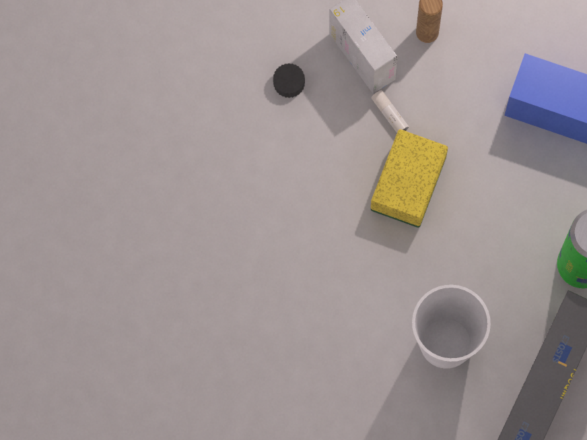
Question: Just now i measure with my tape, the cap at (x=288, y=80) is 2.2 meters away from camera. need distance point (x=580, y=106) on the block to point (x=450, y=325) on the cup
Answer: 0.27 meters.

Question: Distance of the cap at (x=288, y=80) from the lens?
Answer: 2.2 meters.

